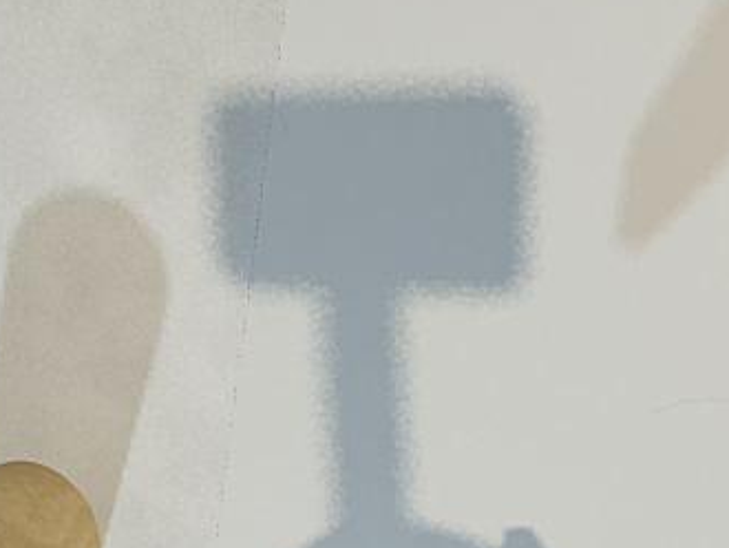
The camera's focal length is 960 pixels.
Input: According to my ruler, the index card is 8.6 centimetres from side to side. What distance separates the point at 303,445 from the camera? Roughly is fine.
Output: 20 centimetres
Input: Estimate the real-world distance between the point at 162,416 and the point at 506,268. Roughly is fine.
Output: 8 centimetres
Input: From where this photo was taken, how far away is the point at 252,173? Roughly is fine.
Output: 20 centimetres
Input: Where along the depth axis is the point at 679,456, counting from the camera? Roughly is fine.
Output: 17 centimetres
